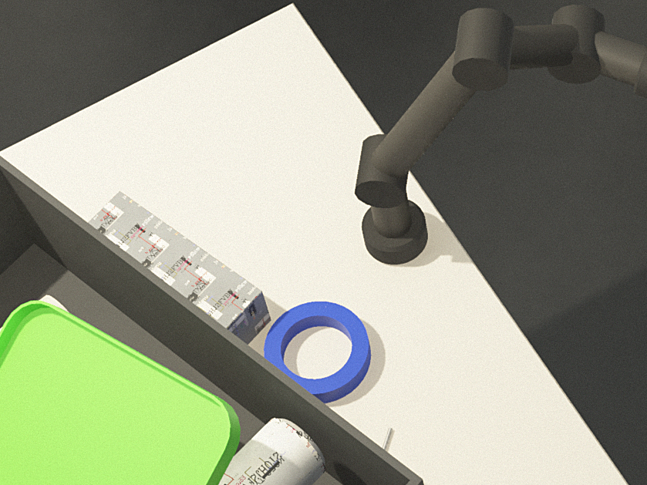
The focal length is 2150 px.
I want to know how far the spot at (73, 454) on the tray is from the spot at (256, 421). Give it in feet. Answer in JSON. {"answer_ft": 0.9}
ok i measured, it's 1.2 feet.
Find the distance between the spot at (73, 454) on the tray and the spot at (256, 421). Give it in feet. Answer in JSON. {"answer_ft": 1.2}
